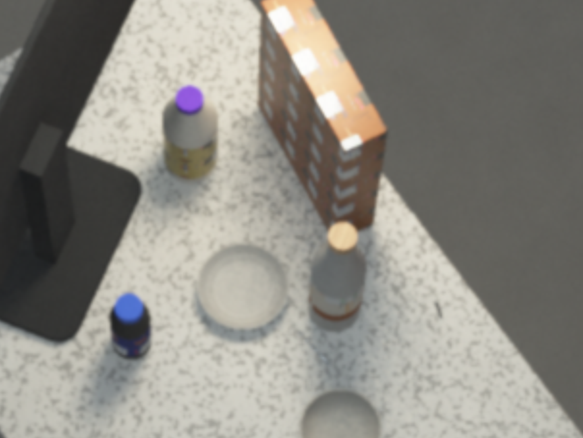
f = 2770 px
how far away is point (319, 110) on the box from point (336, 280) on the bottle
I get 19 centimetres.
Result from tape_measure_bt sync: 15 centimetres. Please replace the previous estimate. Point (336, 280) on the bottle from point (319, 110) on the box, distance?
I get 15 centimetres.
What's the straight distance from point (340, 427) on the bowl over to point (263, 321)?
I get 12 centimetres.
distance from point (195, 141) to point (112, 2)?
14 centimetres
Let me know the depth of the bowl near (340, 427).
The camera is 244 centimetres from the bowl near (340, 427).
